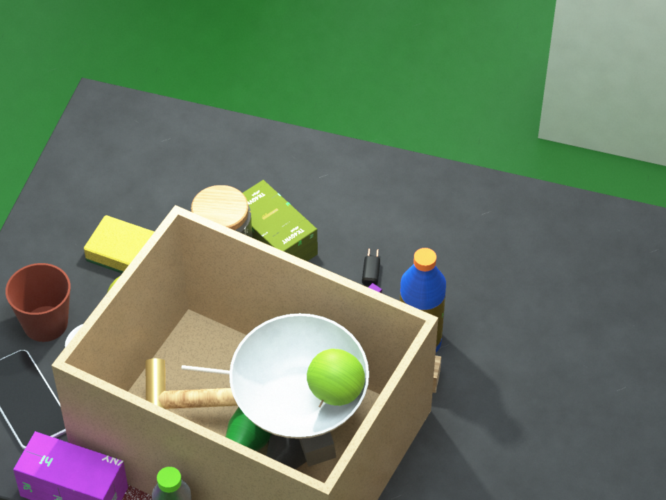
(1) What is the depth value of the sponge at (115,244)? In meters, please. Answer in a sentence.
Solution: Seen from the camera, the sponge at (115,244) lies at a depth of 2.64 m.
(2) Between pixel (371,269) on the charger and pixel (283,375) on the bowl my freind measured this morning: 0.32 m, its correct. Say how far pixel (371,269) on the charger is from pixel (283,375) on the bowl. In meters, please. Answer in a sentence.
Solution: The Euclidean distance from pixel (371,269) on the charger to pixel (283,375) on the bowl measures 0.32 m.
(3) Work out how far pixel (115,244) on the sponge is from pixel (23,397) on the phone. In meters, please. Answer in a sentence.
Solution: Measured in 3D, the distance from pixel (115,244) on the sponge to pixel (23,397) on the phone is 0.28 m.
